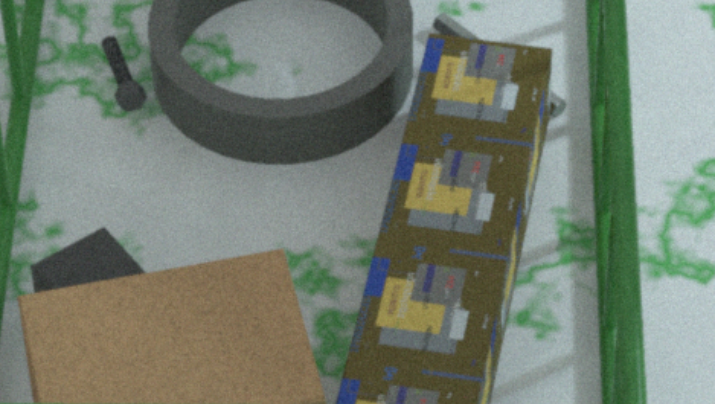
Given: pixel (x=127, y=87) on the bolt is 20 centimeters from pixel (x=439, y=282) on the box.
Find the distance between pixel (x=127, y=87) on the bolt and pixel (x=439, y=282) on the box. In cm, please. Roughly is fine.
20 centimeters.
